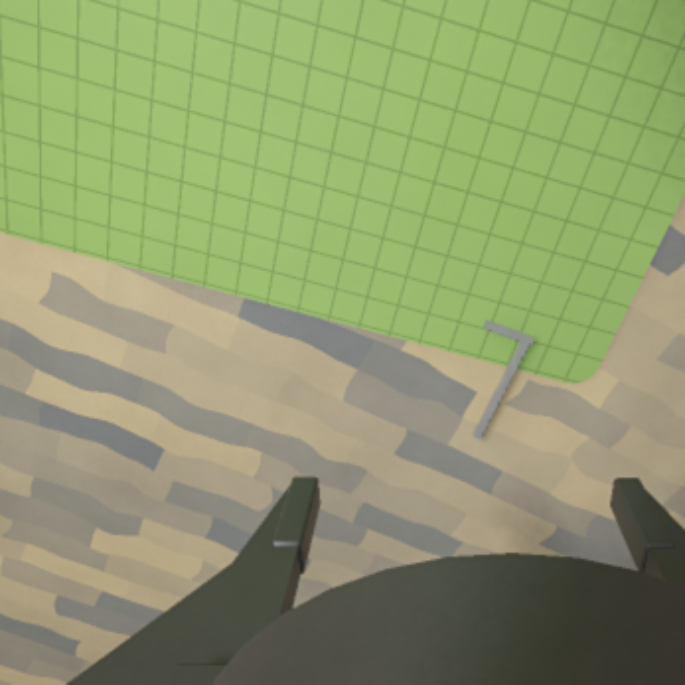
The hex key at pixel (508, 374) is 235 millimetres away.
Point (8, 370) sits 274 millimetres from the camera.
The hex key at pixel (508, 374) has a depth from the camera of 235 millimetres.
